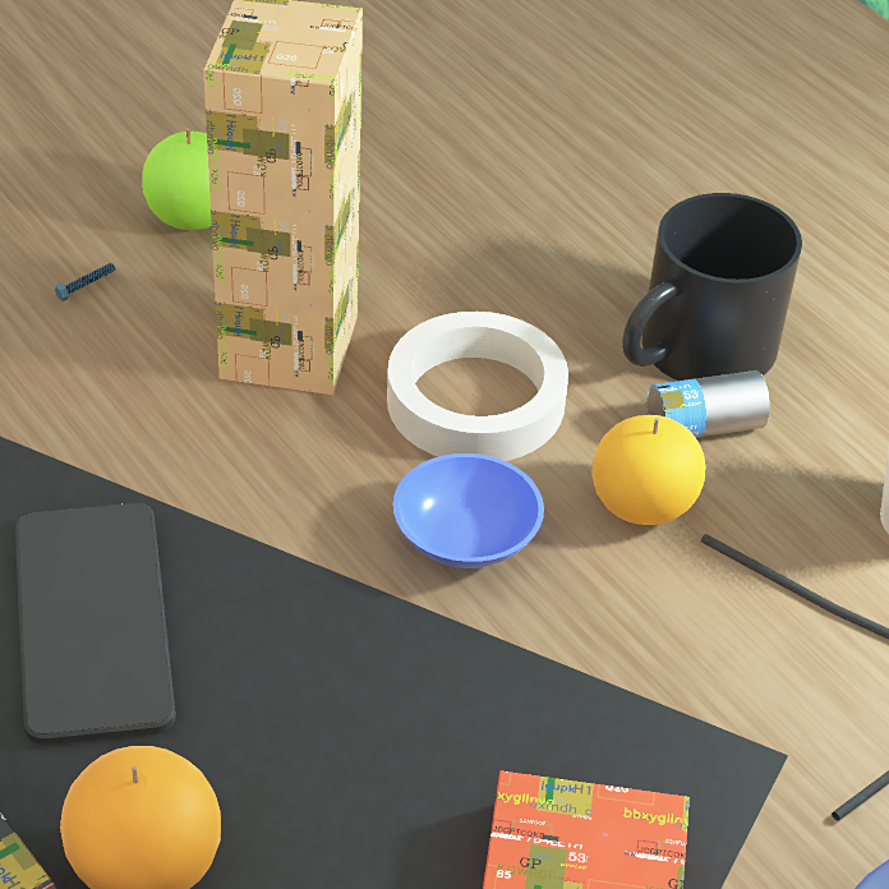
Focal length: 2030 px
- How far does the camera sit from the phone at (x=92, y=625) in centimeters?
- 106 cm
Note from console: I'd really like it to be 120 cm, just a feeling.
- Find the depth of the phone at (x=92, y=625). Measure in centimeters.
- 106 cm
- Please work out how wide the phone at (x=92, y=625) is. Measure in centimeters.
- 8 cm
